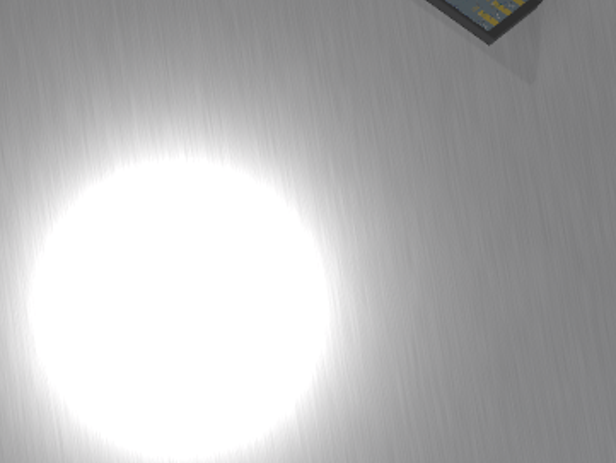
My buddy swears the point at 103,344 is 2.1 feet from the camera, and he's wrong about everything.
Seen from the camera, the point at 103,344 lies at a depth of 8.4 feet.
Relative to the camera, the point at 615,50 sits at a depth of 8.6 feet.
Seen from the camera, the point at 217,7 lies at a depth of 8.6 feet.
